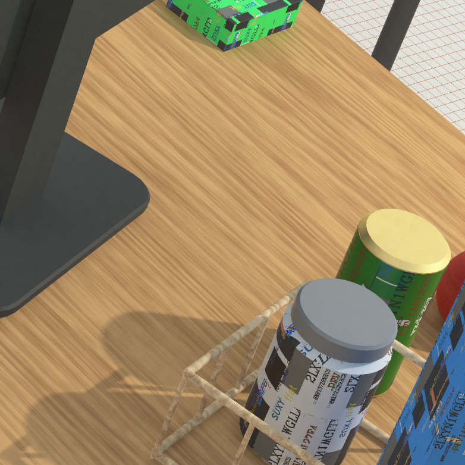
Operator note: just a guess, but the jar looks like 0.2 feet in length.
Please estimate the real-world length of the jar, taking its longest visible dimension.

0.4 feet

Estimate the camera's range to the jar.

5 feet

